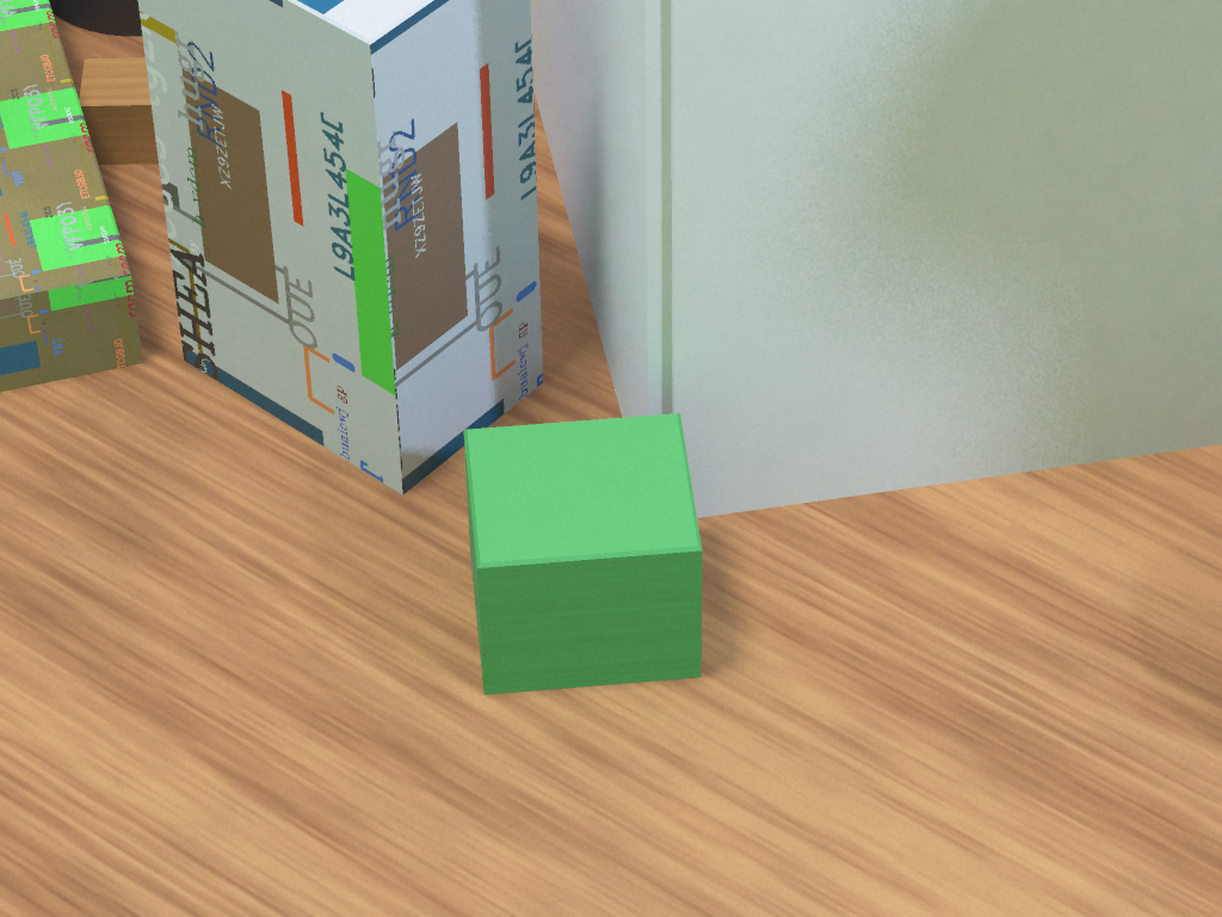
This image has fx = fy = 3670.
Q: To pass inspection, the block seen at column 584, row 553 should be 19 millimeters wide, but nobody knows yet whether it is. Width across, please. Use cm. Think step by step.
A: Depth ~ 95.3 cm
Opposite edges: (472, 562), (700, 544)
Size in pixels = sqrt((700 - 472)**2 + (562 - 544)**2) = 229 px
Physical size = depth * size in pixels / focal length = 95.3 * 229 / 3670 = 5.9 cm
